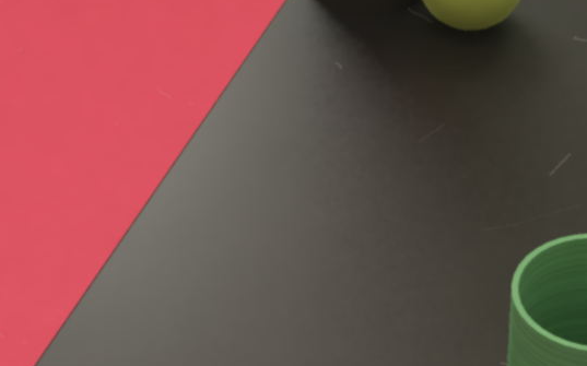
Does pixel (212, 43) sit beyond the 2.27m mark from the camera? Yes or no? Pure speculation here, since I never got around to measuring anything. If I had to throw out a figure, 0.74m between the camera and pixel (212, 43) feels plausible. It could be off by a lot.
Yes.
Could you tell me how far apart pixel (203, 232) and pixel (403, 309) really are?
0.12m.
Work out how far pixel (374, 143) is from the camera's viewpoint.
1.61m.
